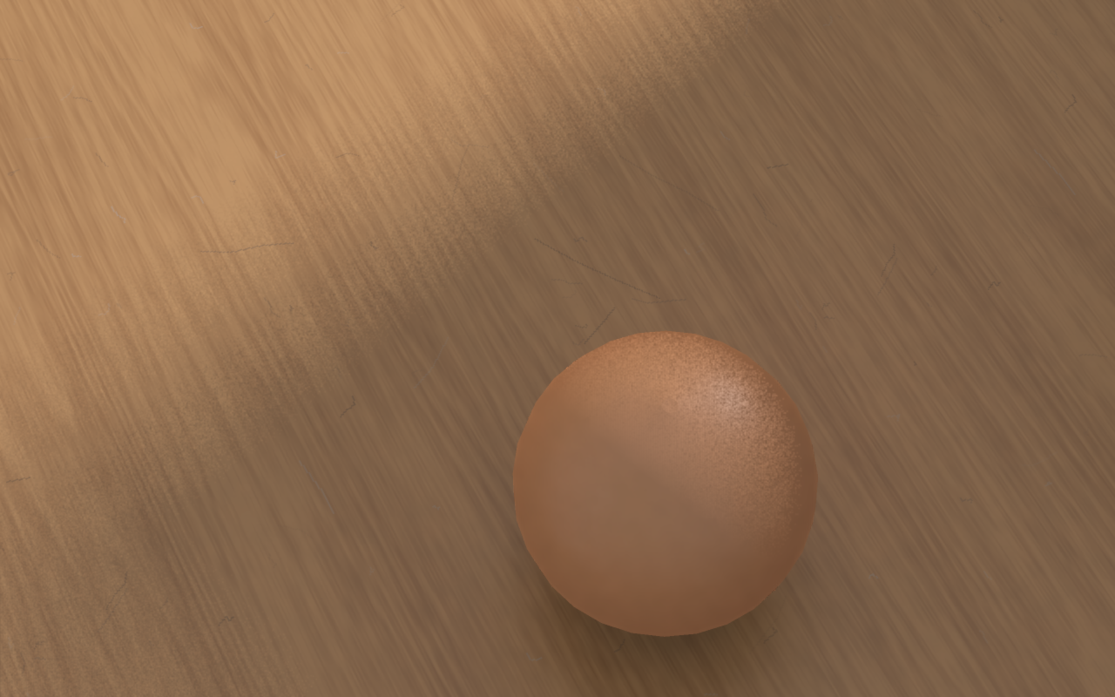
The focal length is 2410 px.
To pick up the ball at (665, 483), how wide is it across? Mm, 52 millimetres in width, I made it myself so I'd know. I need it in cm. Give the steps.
Physical span ~ 5.2 cm (given)
There's nothing to calculate: the width is 5.2 cm.
